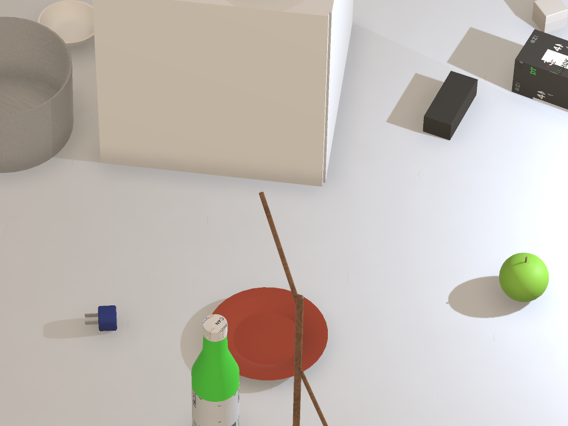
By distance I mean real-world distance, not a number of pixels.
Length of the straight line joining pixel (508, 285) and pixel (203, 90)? 1.6 ft
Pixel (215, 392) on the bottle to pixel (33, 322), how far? 1.2 ft
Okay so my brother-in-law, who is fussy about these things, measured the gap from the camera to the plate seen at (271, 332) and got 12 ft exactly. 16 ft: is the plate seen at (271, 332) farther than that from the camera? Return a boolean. False
